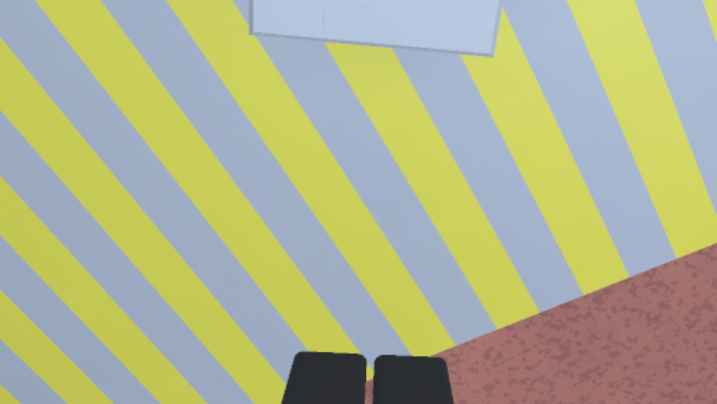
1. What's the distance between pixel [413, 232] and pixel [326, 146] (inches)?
1.6 inches
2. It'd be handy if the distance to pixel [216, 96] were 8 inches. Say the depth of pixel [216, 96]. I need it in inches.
8.5 inches
